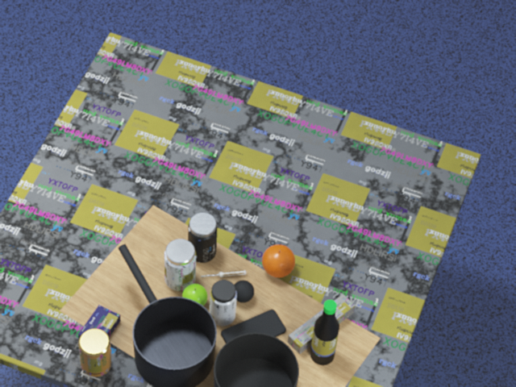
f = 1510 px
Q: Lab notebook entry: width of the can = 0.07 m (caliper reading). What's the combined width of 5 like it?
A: 0.35 m
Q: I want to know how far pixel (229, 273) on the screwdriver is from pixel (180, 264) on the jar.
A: 0.16 m
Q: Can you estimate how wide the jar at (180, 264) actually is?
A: 0.07 m
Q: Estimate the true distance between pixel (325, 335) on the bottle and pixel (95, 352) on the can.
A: 0.52 m
